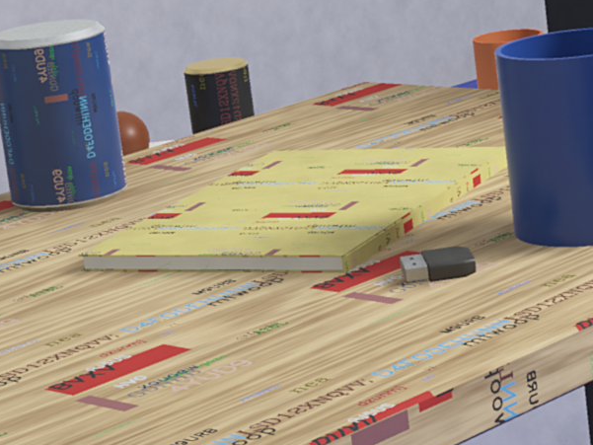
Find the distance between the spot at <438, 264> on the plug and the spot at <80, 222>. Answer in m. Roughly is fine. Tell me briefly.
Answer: Looks like 0.3 m.
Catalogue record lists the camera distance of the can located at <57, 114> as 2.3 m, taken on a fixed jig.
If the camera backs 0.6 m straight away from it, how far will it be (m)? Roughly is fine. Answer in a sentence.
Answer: Going by the figure you gave, it's 2.9 m.
